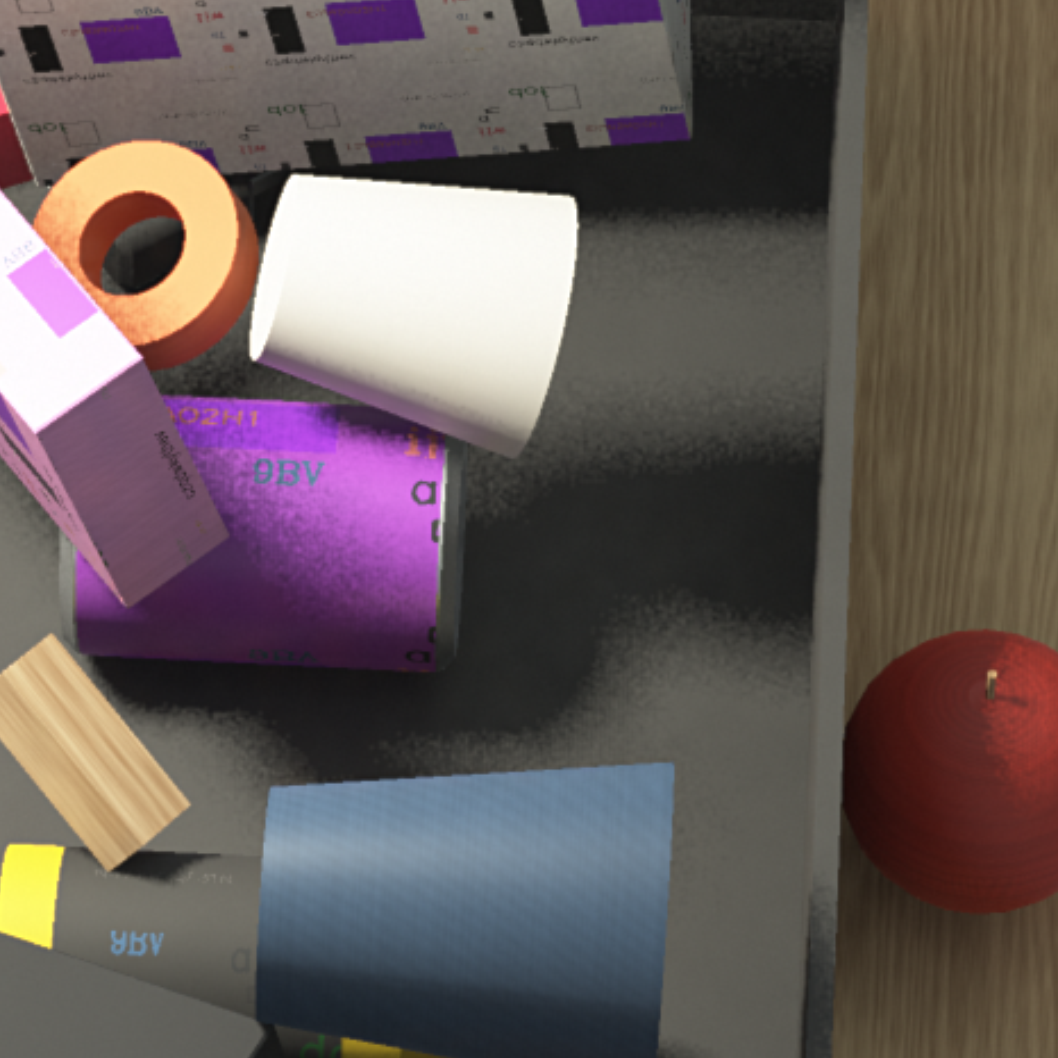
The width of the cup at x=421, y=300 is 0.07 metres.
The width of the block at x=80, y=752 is 0.02 metres.
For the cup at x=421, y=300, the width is 0.07 metres.
